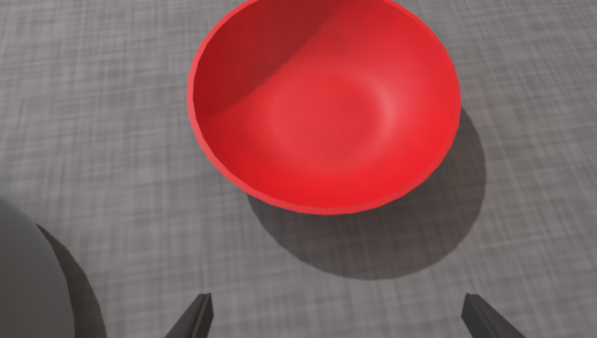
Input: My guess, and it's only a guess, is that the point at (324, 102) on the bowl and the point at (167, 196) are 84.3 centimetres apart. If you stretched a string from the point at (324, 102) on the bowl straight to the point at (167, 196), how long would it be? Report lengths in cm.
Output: Approximately 10.2 centimetres.
